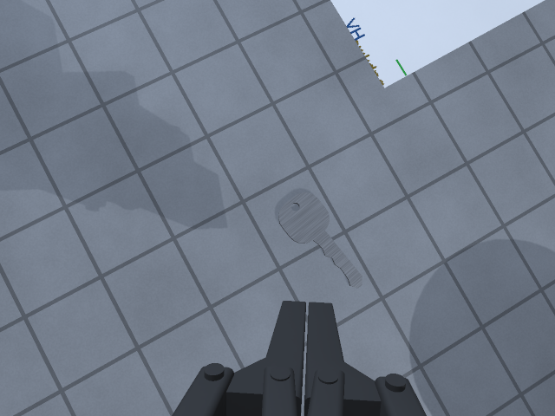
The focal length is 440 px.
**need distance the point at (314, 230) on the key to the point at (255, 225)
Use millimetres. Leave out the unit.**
28

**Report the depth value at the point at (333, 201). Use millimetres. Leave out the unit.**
212

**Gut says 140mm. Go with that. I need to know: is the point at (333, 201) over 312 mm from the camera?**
no

